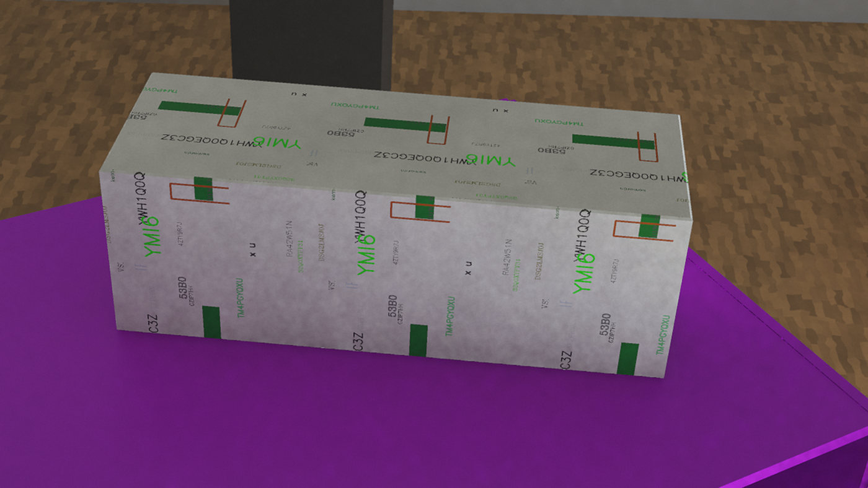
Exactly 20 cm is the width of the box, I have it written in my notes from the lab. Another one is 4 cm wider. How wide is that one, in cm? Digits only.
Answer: 24
